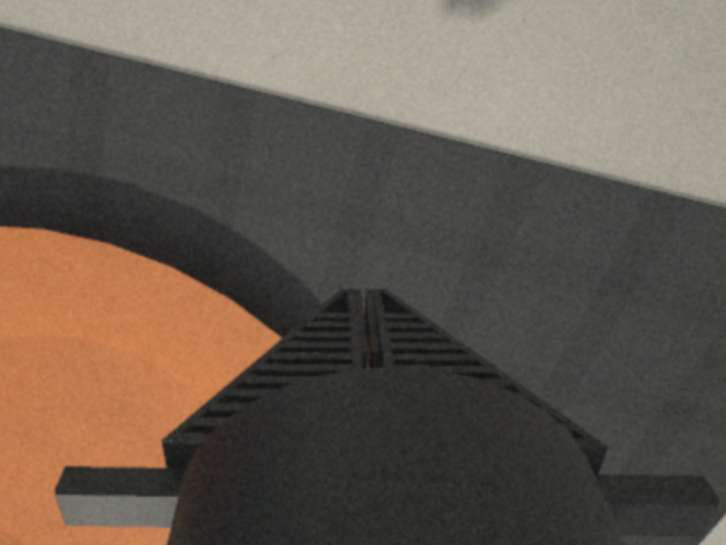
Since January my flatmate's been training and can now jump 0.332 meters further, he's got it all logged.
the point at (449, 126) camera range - 0.198 meters
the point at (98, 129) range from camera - 0.198 meters
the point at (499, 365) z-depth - 0.243 meters
